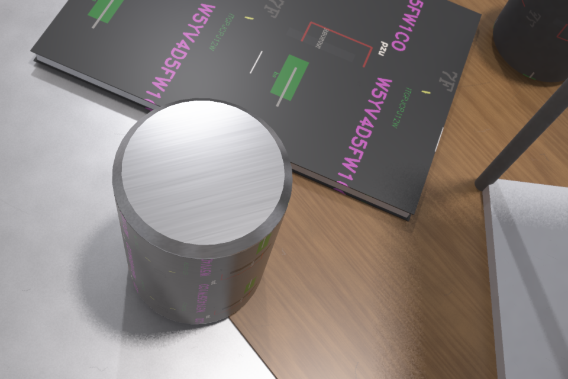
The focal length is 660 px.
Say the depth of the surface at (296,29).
Approximately 43.5 centimeters.
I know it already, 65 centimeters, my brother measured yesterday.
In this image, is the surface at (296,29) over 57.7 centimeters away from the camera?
Yes
